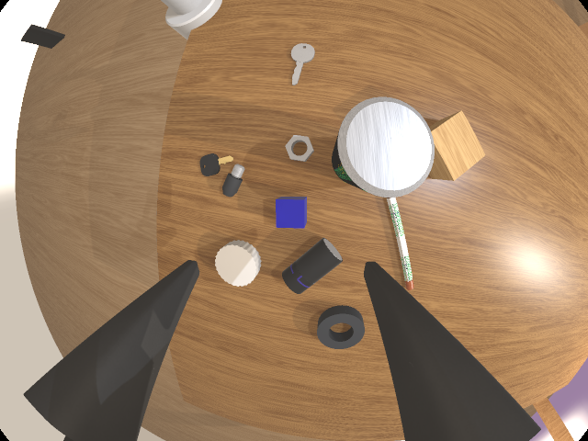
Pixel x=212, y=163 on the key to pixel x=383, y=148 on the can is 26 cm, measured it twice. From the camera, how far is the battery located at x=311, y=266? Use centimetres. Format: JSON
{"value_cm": 28.3}
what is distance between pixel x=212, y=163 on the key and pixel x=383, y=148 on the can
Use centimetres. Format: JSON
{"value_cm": 26}
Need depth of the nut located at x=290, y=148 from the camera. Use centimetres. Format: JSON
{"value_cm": 27.9}
